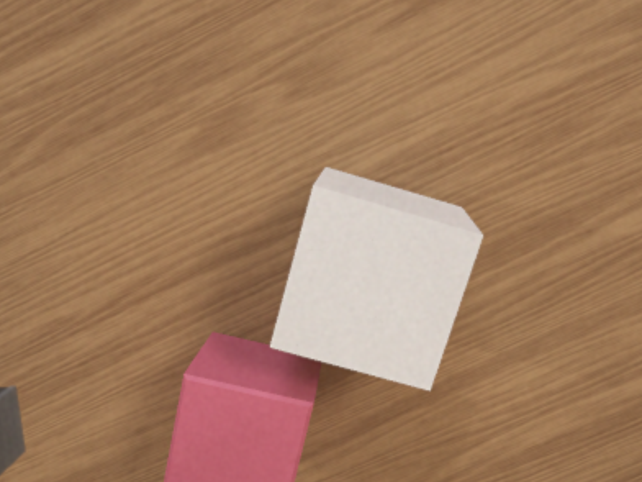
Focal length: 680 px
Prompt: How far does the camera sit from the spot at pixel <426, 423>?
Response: Approx. 28 cm

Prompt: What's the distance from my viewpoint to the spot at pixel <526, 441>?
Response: Approx. 28 cm

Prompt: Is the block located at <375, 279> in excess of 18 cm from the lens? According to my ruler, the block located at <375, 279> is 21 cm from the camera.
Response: Yes

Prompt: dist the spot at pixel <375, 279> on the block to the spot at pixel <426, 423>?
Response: Approx. 10 cm

